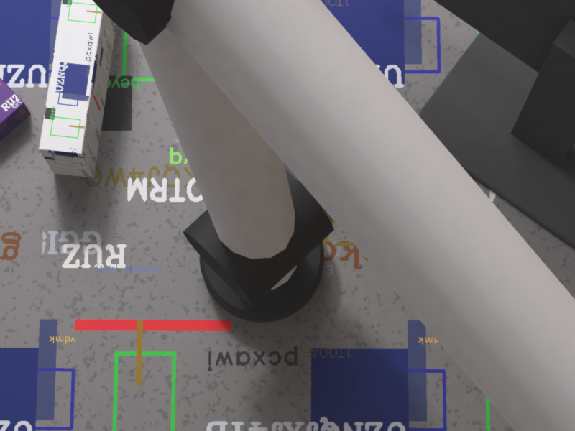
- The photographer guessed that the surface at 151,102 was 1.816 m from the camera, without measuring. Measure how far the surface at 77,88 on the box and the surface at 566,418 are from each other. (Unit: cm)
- I'd say 77.7 centimetres.
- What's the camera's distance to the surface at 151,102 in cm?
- Roughly 156.5 centimetres from the viewpoint.
